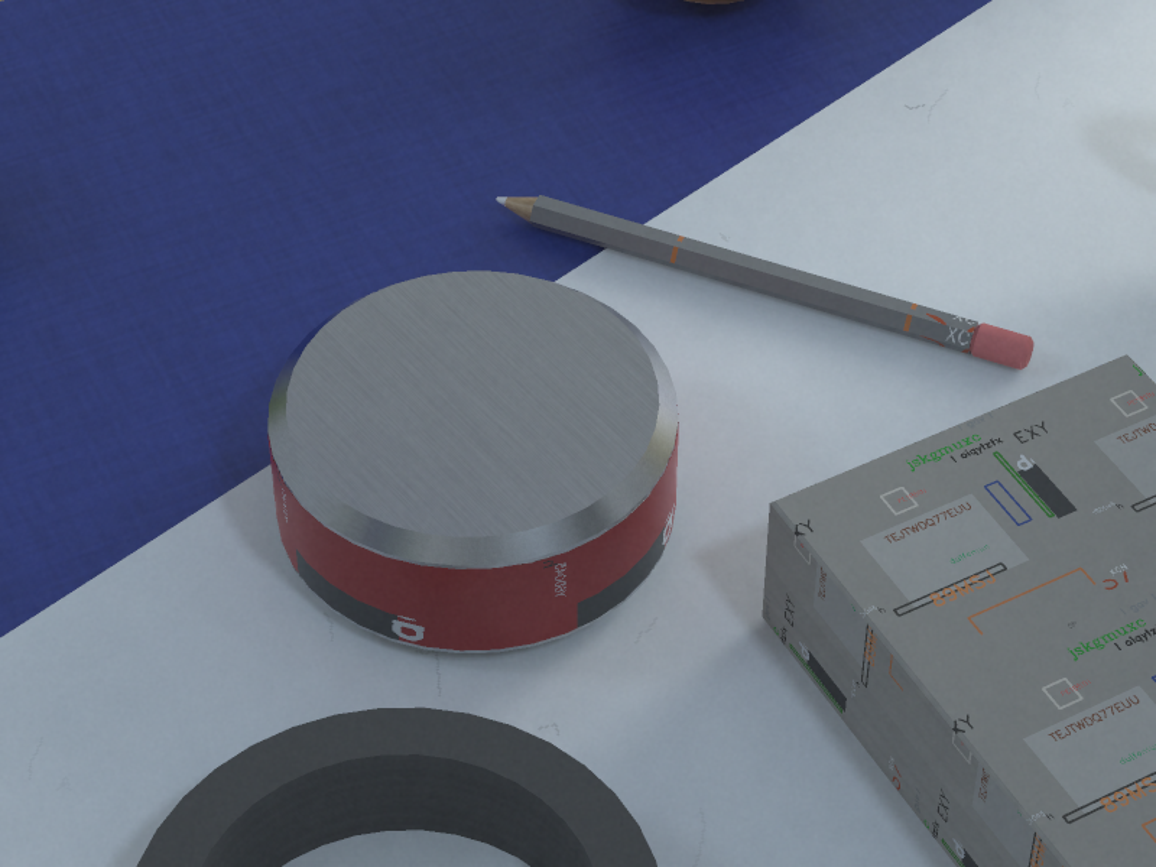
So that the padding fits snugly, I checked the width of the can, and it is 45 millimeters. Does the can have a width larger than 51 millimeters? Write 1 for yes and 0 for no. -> 0
